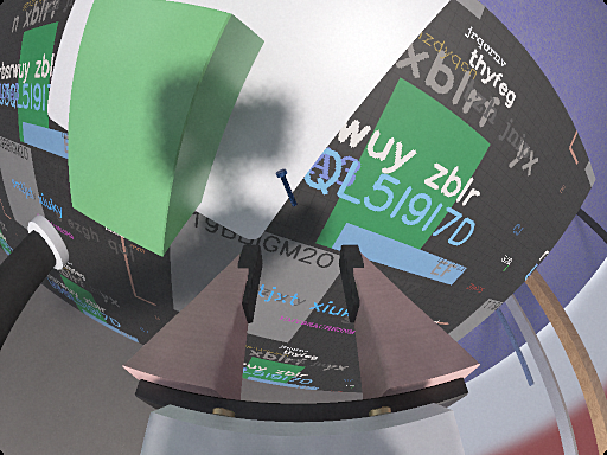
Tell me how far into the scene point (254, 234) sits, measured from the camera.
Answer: 18.5 cm
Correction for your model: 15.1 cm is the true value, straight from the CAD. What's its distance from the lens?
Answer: 15.1 cm
